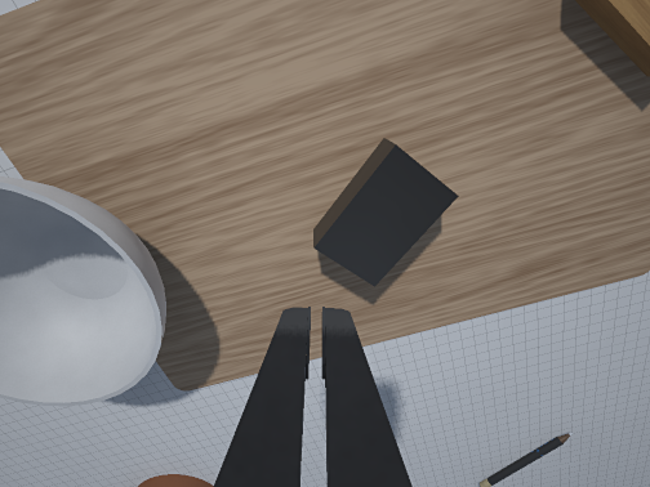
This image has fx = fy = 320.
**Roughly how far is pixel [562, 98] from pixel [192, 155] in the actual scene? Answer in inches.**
Estimated: 8.4 inches.

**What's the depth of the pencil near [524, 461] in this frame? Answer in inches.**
The pencil near [524, 461] sits about 12.7 inches away.

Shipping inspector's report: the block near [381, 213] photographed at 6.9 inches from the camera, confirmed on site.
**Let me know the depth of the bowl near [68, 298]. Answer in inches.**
That's 8.5 inches.

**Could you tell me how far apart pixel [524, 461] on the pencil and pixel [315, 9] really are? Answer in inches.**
Straight line: 17.1 inches.

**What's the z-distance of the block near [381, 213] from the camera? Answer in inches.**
The camera is 6.9 inches from the block near [381, 213].

